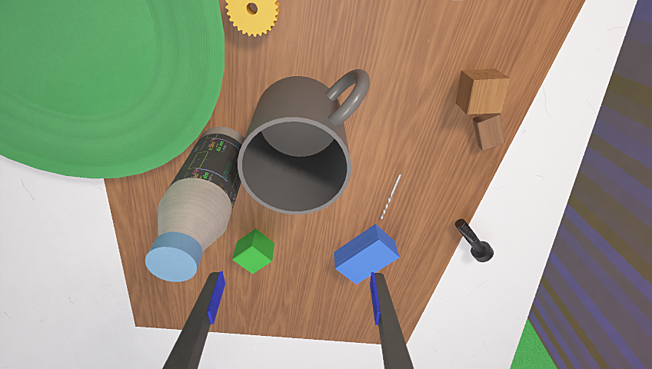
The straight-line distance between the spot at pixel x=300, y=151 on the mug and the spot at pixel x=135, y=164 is 15.2cm.
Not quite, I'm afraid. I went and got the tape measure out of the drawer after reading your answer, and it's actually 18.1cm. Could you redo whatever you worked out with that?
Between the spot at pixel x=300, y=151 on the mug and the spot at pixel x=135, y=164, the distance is 18.1cm.
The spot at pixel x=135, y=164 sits 37.8cm from the camera.
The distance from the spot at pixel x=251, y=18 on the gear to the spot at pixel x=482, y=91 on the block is 22.4cm.
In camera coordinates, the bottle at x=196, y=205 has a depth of 27cm.
